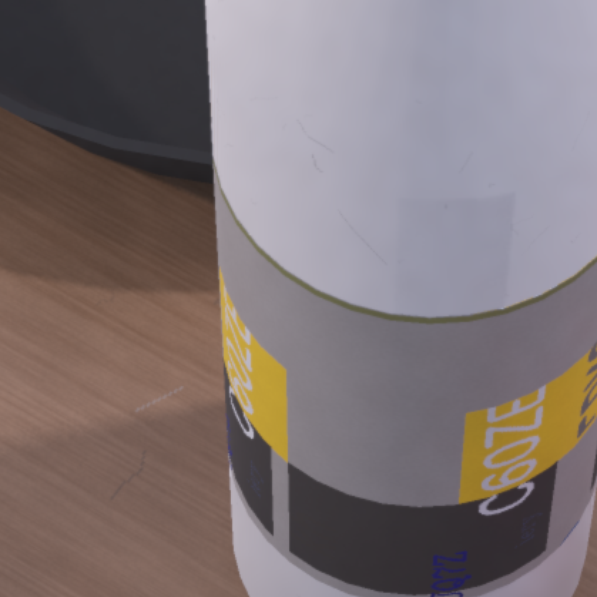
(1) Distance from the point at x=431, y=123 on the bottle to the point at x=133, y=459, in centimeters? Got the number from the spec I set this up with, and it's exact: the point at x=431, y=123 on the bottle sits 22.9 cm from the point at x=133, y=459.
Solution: From what you told me, 22.9 cm.
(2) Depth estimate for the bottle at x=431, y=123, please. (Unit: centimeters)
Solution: It's 52.2 cm away.
